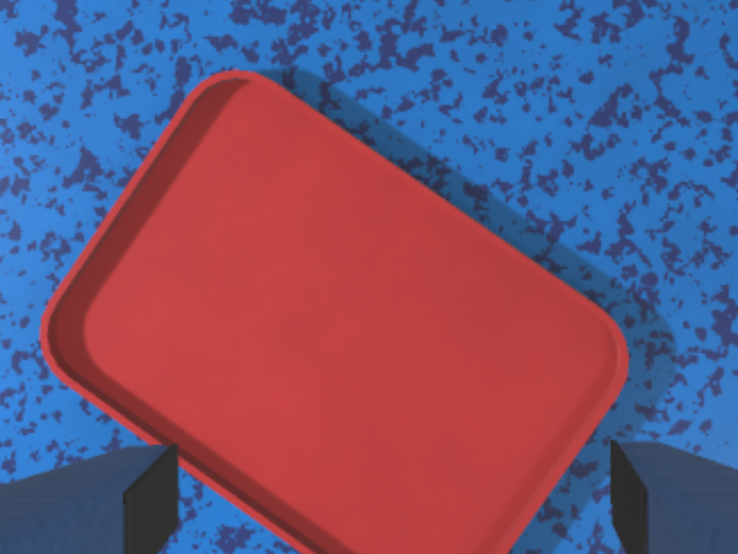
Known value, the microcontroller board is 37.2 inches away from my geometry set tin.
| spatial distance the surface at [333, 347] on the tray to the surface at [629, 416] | 4.4 inches |
